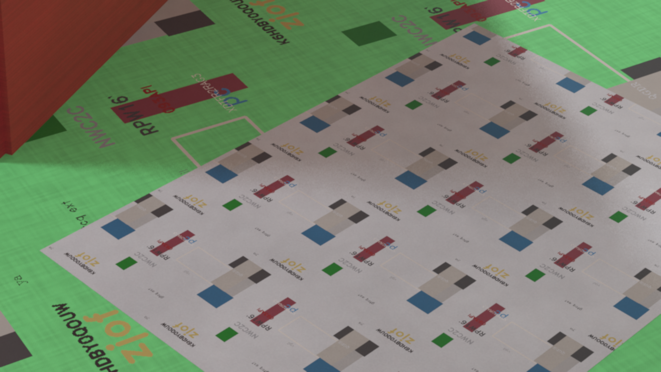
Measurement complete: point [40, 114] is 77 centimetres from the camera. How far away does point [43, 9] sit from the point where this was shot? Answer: 74.4 centimetres
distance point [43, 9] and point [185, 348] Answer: 19.2 centimetres
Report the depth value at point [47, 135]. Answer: 76.8 centimetres
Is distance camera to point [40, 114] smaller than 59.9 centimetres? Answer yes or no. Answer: No
